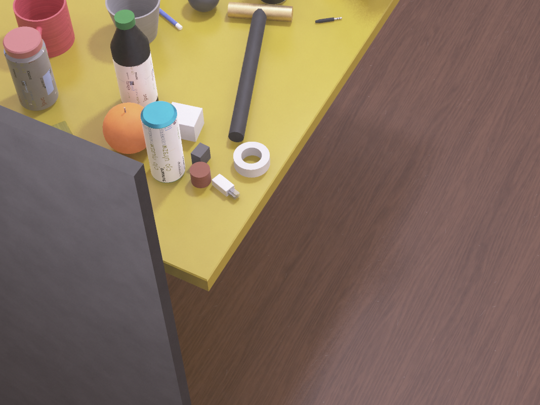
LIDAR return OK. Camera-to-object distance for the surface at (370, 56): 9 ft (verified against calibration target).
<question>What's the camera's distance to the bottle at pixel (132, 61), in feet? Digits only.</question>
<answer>5.5</answer>
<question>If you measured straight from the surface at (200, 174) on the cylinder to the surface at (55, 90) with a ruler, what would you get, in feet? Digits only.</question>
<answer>1</answer>
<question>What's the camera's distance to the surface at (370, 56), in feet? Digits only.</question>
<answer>9</answer>
